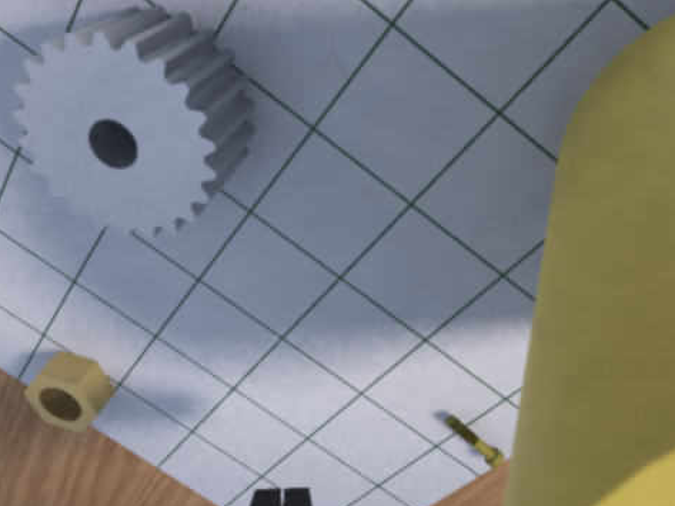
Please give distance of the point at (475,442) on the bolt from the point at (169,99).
0.107 m.
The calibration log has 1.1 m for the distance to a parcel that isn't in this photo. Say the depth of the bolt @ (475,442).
0.152 m.
